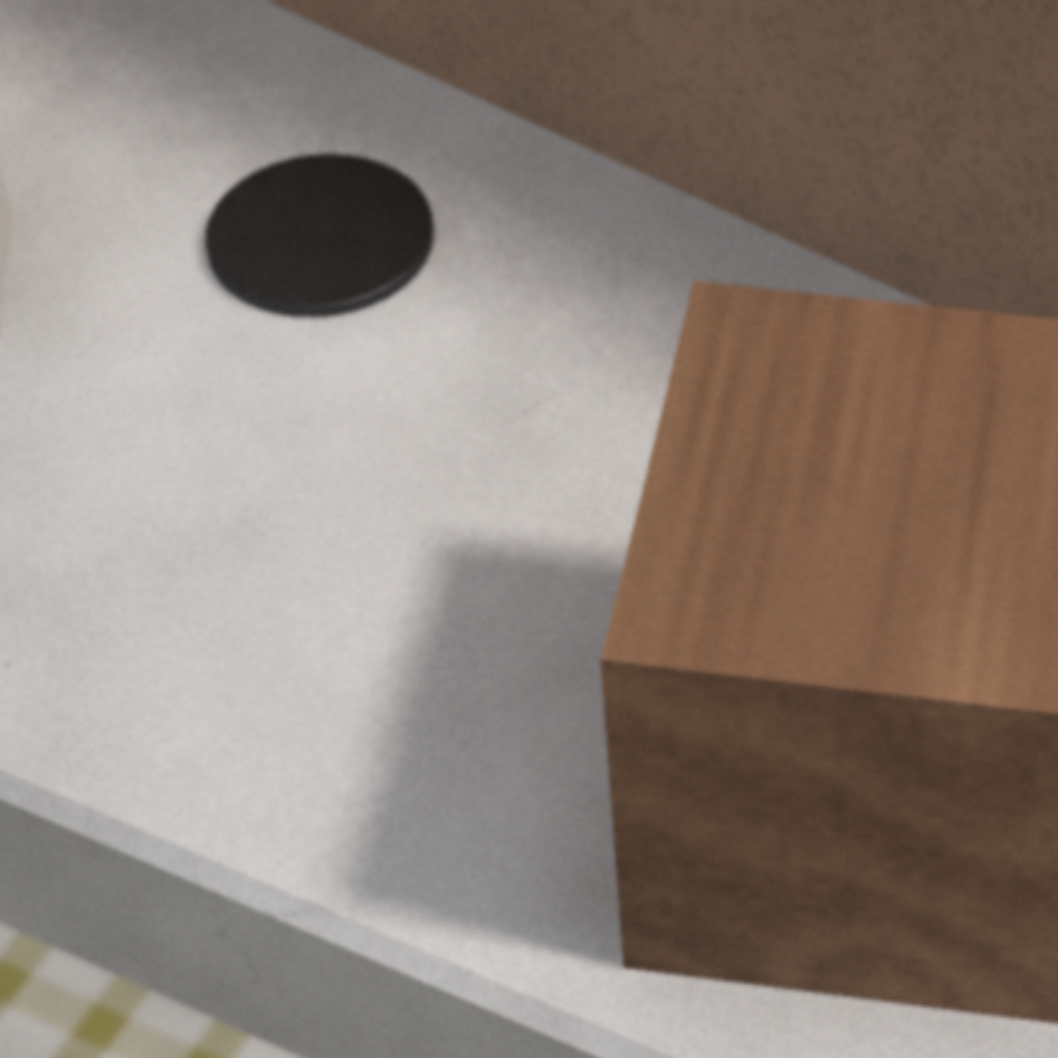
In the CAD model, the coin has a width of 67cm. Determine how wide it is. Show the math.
67cm can't be right, so I'll go by the picture.
Distance from the camera: about 32.2 cm
Edge pixels: (206, 236), (434, 236)
Size in the image = 434 - 206 = 228 px
Focal length: about 2840 px
Actual size = distance from the camera * size in the image / focal length = 32.2 * 228 / 2840 = 2.6 cm
